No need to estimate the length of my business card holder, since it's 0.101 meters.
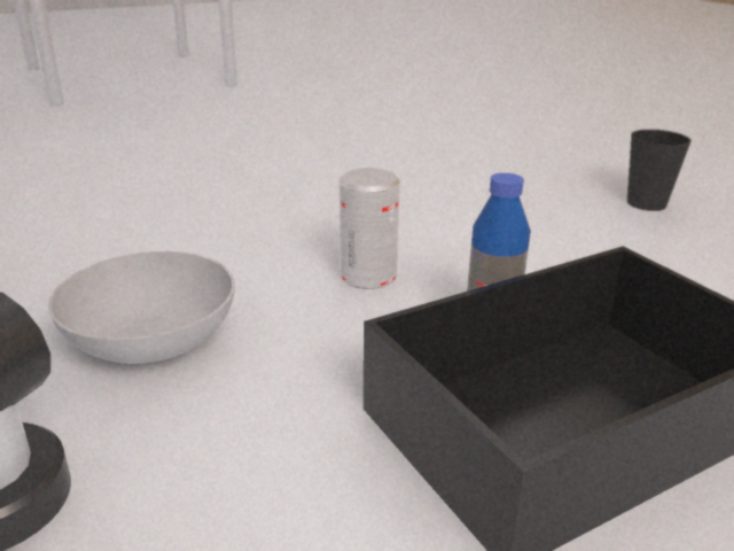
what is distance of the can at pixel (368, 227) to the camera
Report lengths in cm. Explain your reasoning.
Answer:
Actual size ≈ 13.2 cm
Edge pixels: (369, 168), (369, 288)
Size in the image = 288 - 168 = 120 px
Focal length ≈ 700 px
Distance = focal length × actual size / size in the image = 700 × 13.2 / 120 = 77.0 cm
